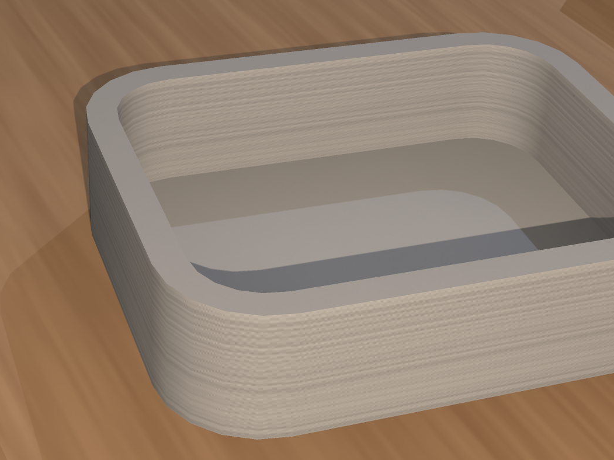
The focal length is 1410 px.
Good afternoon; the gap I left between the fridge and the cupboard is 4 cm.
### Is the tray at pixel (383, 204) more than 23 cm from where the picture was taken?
Yes.

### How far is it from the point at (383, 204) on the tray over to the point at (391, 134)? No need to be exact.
3 cm.

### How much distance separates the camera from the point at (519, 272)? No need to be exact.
28 cm.

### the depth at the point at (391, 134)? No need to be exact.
37 cm.

